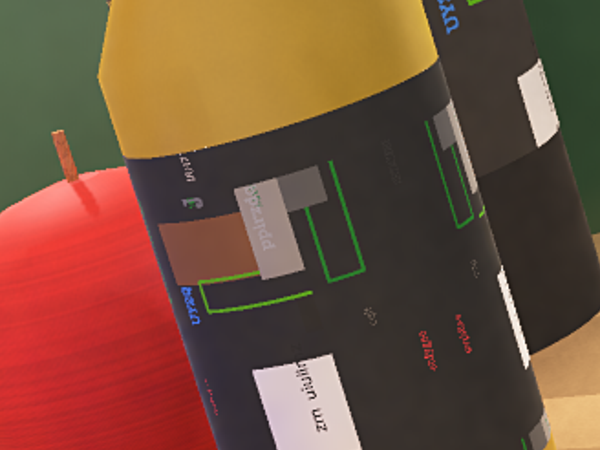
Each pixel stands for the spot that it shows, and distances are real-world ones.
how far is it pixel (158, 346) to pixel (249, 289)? 74mm.
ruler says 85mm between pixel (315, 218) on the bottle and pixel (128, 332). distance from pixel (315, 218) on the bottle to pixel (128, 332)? 85mm.
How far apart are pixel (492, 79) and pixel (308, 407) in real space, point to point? 151mm.
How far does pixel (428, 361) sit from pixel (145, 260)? 89mm.
